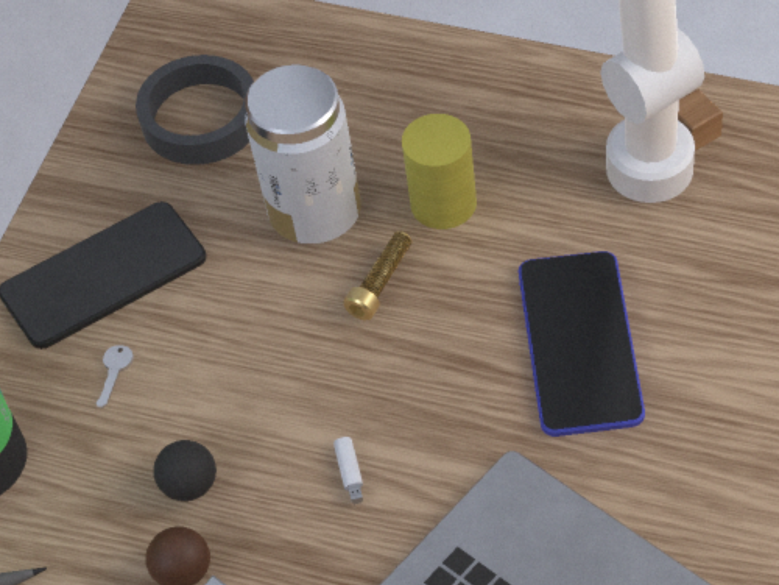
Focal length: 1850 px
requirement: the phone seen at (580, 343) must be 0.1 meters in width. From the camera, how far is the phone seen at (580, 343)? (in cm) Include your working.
True size ≈ 7.4 cm
Edge pixels: (531, 350), (629, 336)
Size in pixels = √((629 - 531)² + (350 - 336)²) = 99 px
Depth = focal length × true size / size in pixels = 1850 × 7.4 / 99 = 138.3 cm
